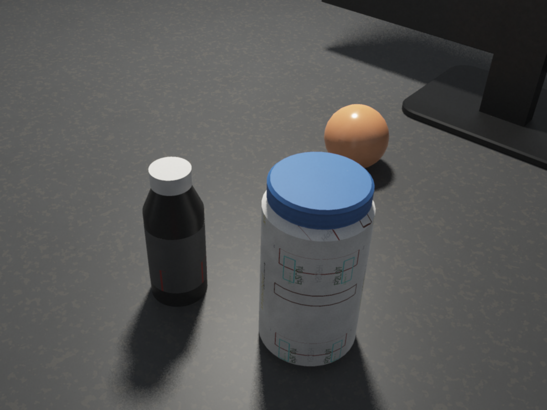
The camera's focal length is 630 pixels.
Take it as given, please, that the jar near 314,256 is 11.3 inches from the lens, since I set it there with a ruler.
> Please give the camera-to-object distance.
The stated value is 11.3 inches.
